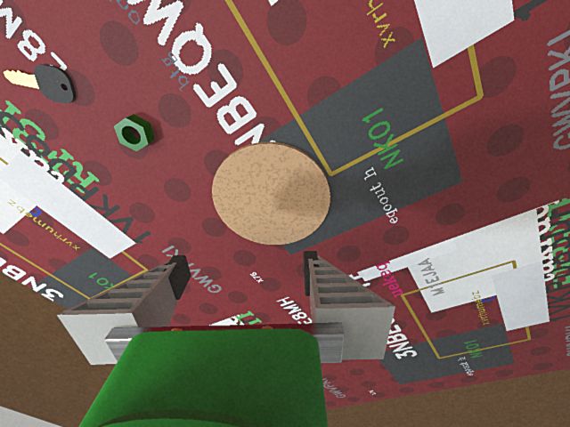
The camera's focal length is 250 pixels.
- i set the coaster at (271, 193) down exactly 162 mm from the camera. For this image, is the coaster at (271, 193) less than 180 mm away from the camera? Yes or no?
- yes
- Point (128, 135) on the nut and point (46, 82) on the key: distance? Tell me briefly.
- 44 mm
